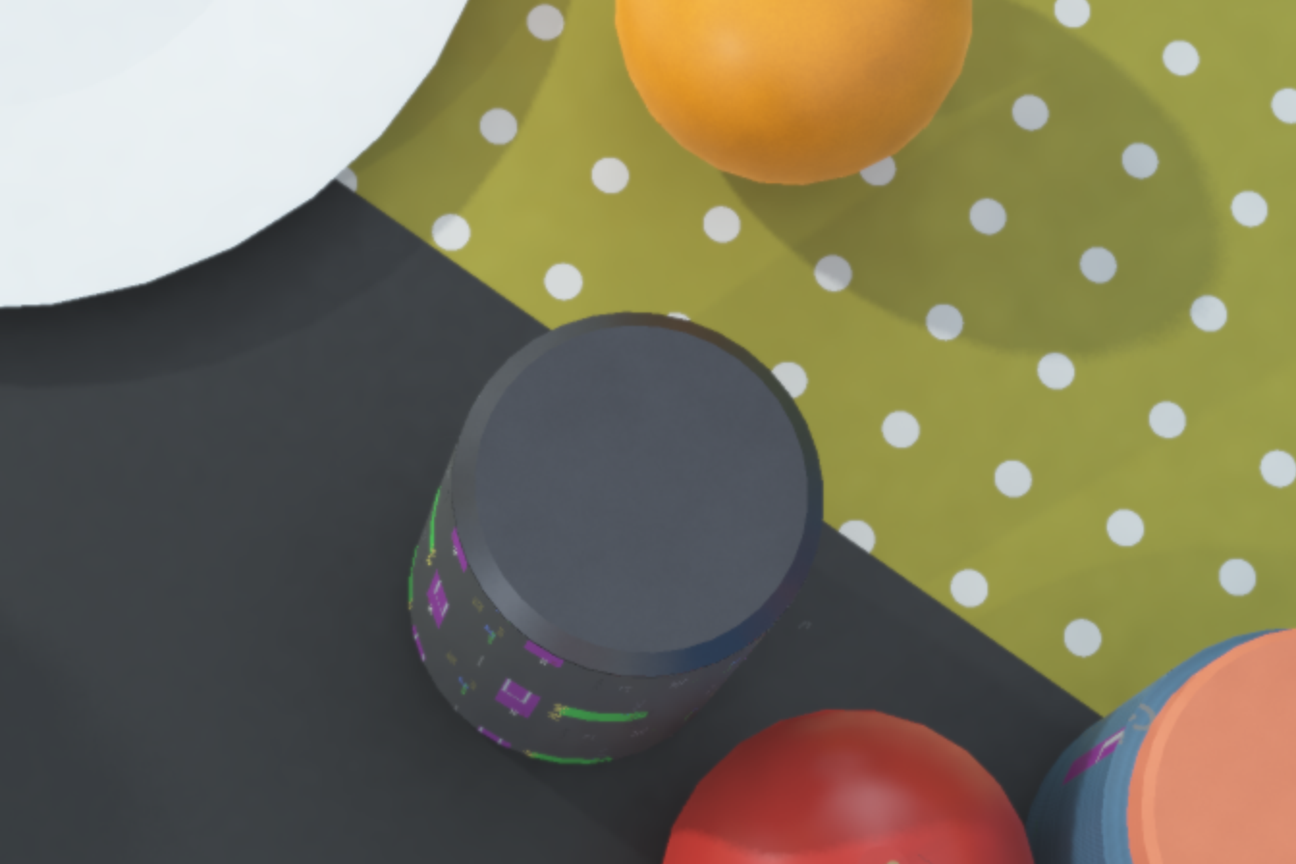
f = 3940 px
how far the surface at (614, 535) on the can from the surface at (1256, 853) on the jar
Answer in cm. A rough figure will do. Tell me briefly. Around 14 cm, point to point.
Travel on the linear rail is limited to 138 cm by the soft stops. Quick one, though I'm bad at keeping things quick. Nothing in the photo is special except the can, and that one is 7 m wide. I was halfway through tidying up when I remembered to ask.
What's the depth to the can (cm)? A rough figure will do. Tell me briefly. It's 77 cm away.
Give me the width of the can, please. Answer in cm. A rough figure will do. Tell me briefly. Roughly 7 cm. The 7 m figure must have the wrong number or unit.
